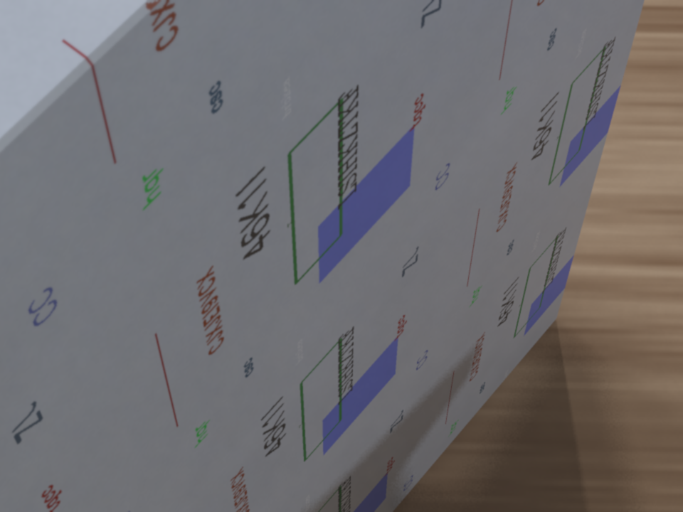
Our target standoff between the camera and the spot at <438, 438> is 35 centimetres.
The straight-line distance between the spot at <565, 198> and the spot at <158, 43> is 24 centimetres.
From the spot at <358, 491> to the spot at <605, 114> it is 11 centimetres.
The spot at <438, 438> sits 48 centimetres from the camera.
